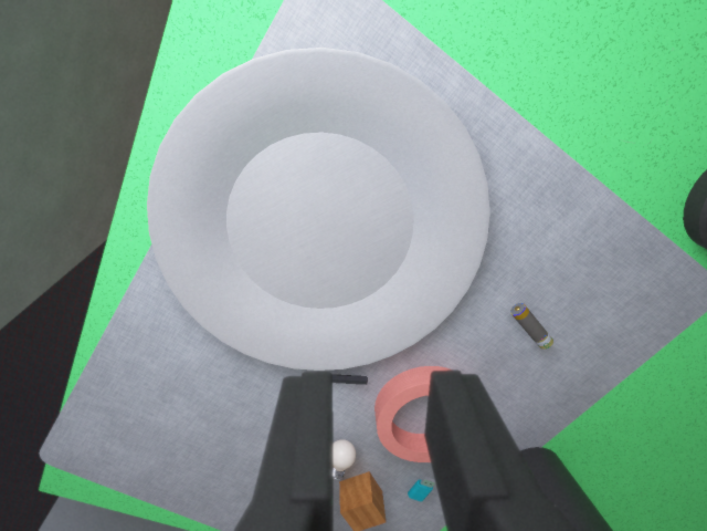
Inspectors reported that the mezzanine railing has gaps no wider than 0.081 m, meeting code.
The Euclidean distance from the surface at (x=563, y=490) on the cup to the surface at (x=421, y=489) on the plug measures 0.145 m.
